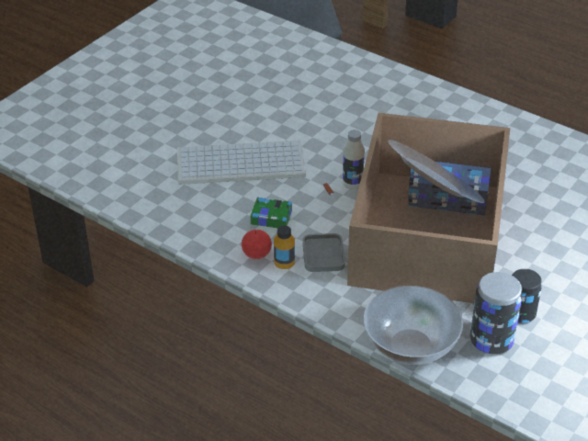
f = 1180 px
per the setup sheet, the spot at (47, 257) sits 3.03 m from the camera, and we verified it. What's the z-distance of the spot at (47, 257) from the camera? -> 3.03 m.
